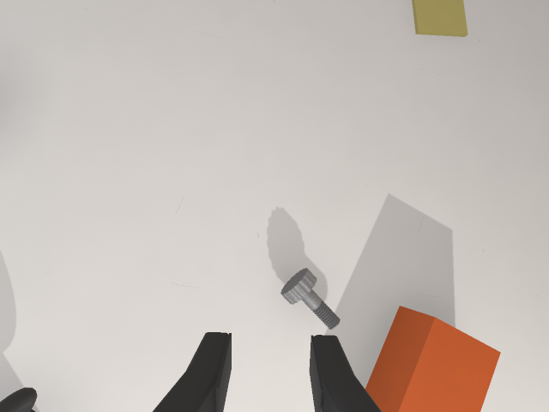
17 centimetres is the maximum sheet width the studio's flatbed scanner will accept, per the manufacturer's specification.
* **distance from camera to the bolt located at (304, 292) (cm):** 24.5
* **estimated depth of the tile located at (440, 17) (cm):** 32.5
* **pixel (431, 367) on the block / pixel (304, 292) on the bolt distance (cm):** 10.3
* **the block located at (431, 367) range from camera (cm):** 23.6
